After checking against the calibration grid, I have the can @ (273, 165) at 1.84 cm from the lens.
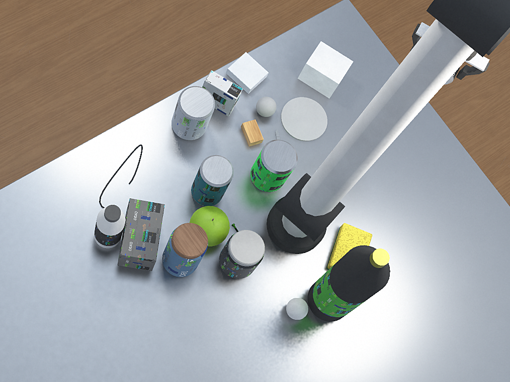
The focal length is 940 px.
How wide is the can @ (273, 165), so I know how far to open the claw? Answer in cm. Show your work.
1.84 cm can't be right, so I'll go by the picture.
Depth: about 183.8 cm
Endpoints: (258, 155), (288, 175)
Size in the image = sqrt((288 - 258)^2 + (175 - 155)^2) = 36 px
Real size = depth * size in the image / focal length = 183.8 * 36 / 940 = 7.0 cm
